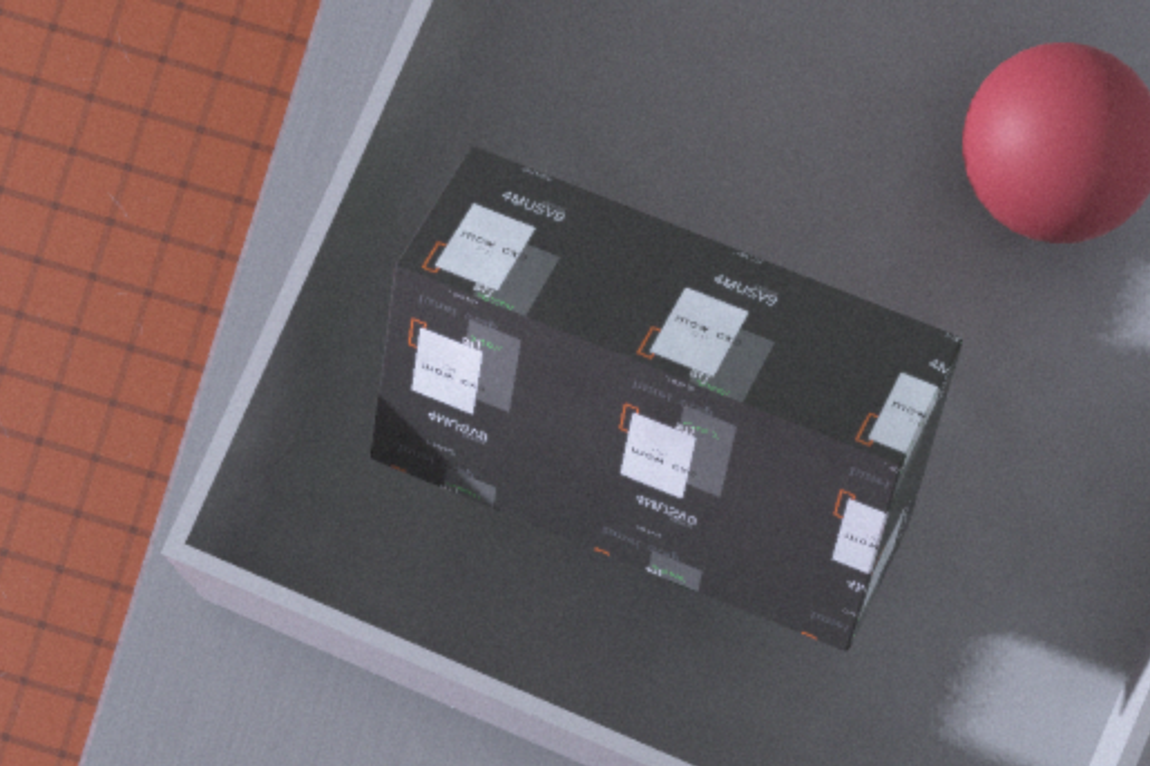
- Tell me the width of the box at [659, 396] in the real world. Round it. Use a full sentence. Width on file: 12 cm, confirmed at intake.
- The box at [659, 396] has a width of 12 cm.
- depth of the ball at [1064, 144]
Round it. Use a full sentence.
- Relative to the camera, the ball at [1064, 144] sits at a depth of 148 cm.
